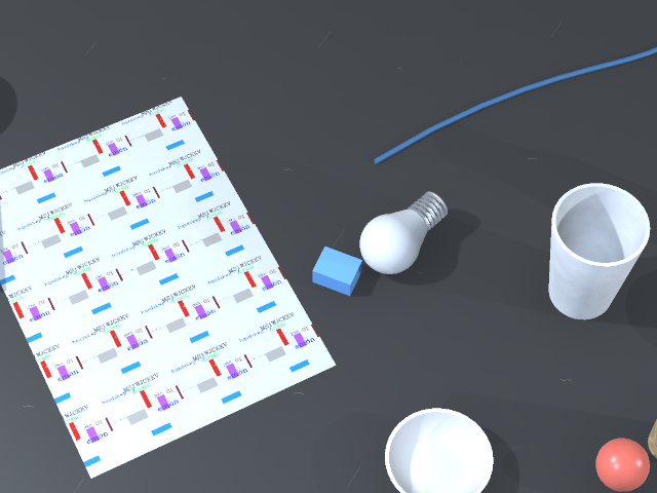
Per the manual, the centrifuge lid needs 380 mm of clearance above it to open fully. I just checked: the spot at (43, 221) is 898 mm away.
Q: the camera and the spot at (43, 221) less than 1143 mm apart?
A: yep
